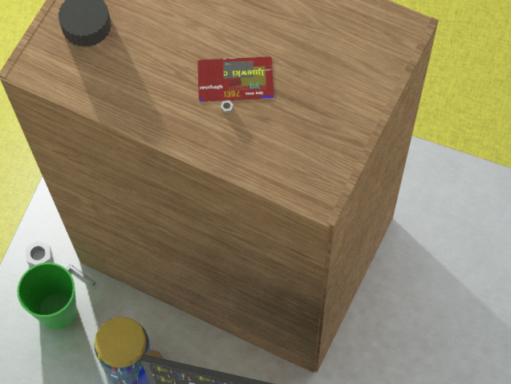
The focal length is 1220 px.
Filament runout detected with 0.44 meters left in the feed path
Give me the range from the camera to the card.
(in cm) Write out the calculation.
Physical size ≈ 8.5 cm
Edges: (198, 80), (272, 77)
Size in pixels = √((272 - 198)² + (80 - 77)²) = 74 px
Depth = focal length × physical size / size in pixels = 1220 × 8.5 / 74 = 140.1 cm
